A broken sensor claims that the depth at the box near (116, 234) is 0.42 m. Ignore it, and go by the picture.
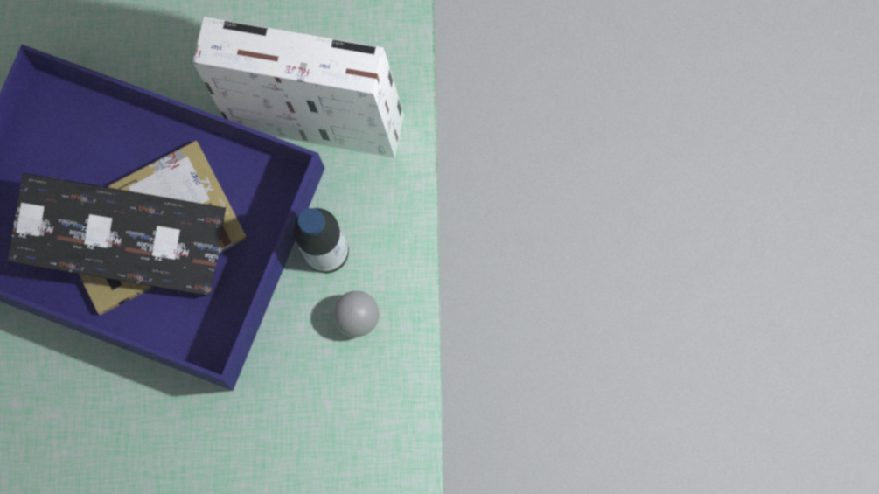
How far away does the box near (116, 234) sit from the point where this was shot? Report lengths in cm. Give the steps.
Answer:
True size ~ 25.0 cm
Edge pixels: (15, 217), (218, 251)
Size in the image = sqrt((218 - 15)**2 + (251 - 217)**2) = 206 px
Focal length ~ 2600 px
Depth = focal length * true size / size in the image = 2600 * 25.0 / 206 = 315.5 cm
